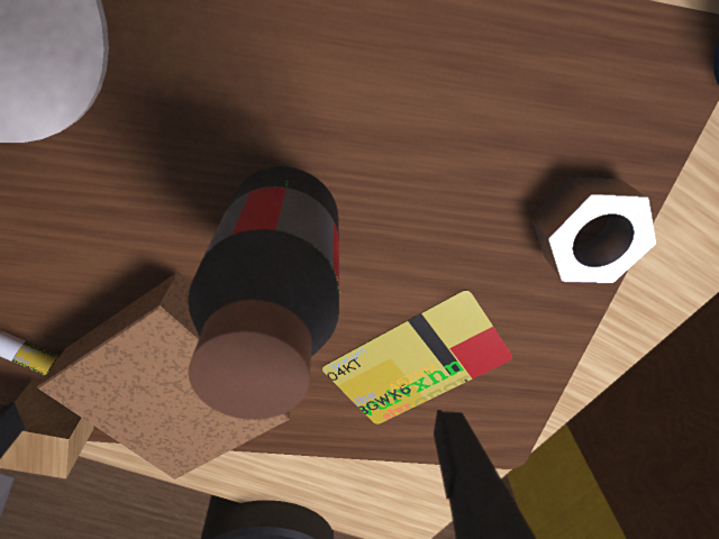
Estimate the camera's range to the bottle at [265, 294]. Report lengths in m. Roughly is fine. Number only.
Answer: 0.12
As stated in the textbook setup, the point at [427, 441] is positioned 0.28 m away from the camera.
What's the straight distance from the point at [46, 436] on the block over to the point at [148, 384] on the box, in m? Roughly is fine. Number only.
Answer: 0.06
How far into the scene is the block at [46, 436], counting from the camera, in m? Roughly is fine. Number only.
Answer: 0.22
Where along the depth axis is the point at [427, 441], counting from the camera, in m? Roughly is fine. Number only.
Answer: 0.28
